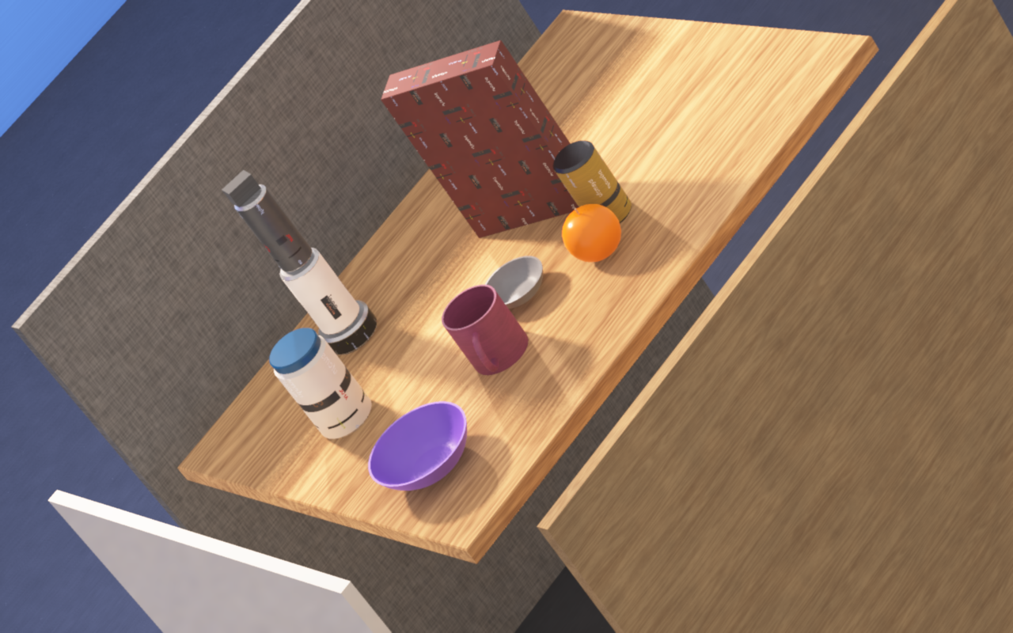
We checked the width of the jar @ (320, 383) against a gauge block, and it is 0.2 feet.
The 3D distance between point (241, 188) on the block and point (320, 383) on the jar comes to 0.7 feet.
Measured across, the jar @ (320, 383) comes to 0.2 feet.
